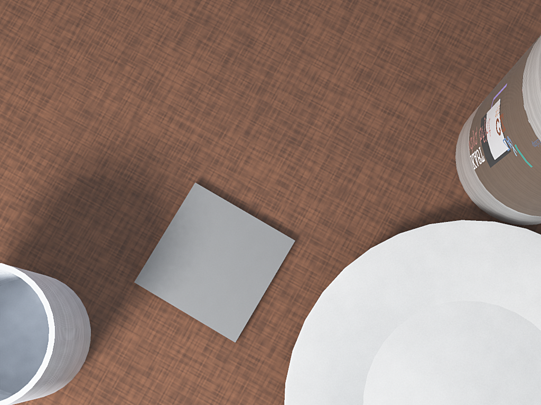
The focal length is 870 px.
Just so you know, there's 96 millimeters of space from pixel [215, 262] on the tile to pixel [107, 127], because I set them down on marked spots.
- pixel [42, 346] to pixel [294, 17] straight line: 225 millimeters
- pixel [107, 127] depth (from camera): 475 millimeters
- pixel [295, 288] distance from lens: 461 millimeters
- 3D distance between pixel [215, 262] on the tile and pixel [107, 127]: 96 millimeters
